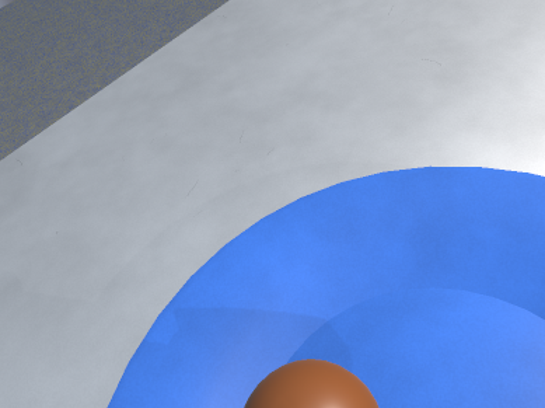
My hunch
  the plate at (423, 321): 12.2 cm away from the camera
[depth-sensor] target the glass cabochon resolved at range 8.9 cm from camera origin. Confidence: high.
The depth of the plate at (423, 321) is 14.7 cm.
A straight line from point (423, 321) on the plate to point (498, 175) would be 6.1 cm long.
